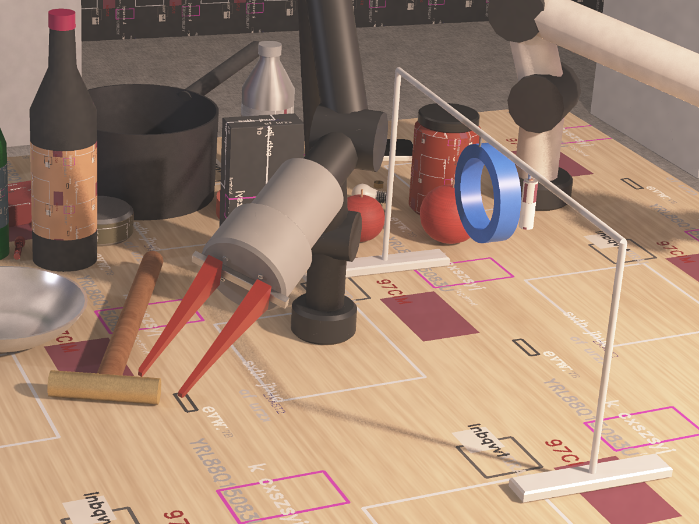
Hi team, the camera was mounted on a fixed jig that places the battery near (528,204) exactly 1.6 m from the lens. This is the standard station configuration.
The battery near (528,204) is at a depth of 1.6 m.
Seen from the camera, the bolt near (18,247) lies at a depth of 1.93 m.
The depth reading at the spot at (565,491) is 1.52 m.
